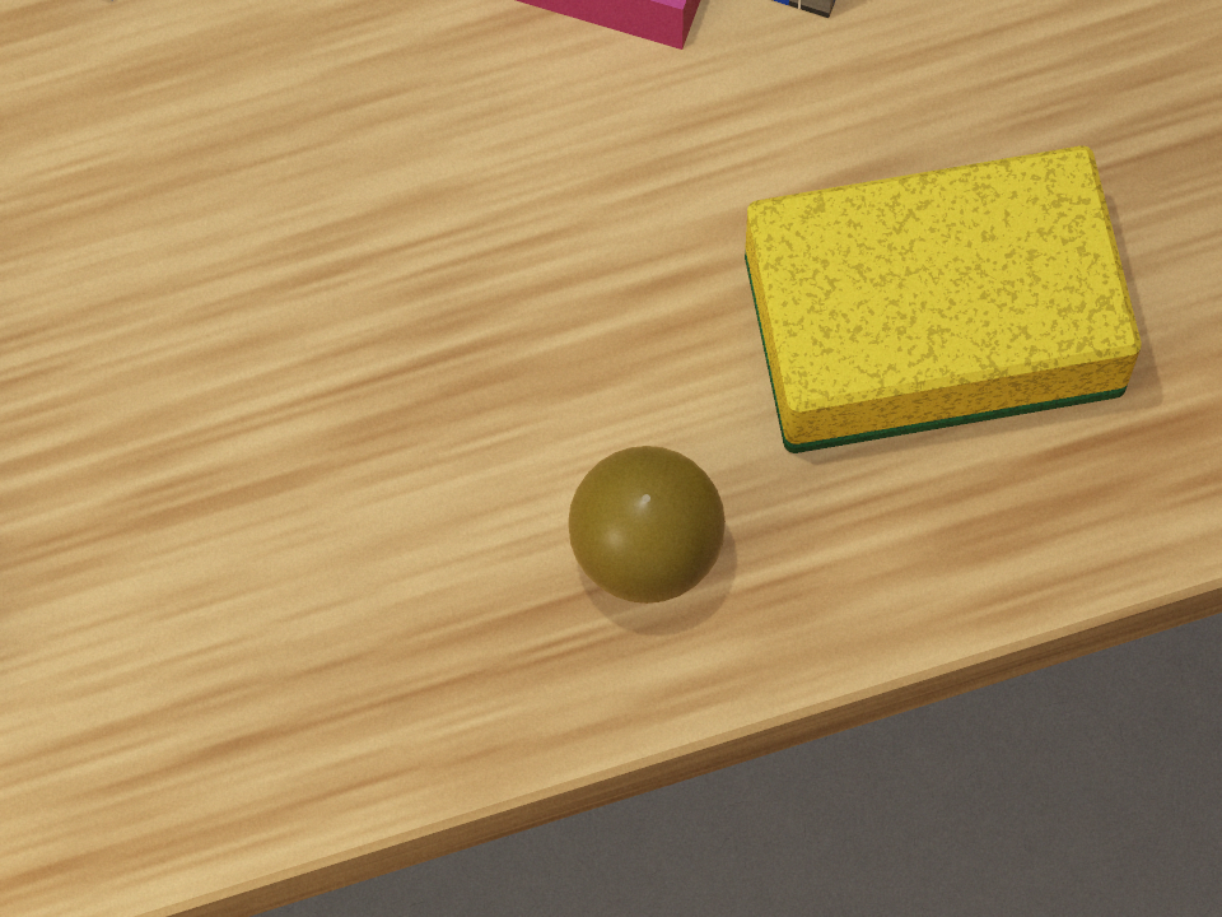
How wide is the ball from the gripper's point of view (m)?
0.039 m
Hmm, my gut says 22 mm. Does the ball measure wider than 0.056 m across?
No
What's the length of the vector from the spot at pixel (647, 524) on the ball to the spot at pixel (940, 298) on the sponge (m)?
0.098 m
